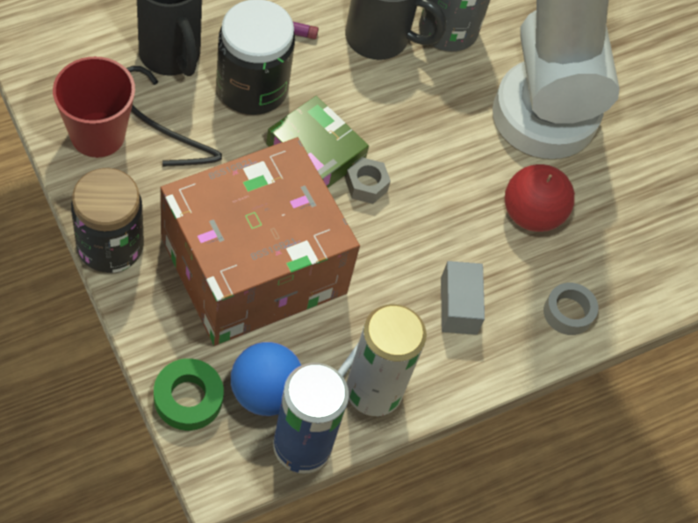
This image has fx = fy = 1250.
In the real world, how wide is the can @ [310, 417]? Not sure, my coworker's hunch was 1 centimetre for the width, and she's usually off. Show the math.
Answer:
Distance: about 103.2 cm
Edge pixels: (279, 412), (340, 424)
Size in the image = sqrt((340 - 279)^2 + (424 - 412)^2) = 62 px
True size = distance * size in the image / focal length = 103.2 * 62 / 1250 = 5.1 cm
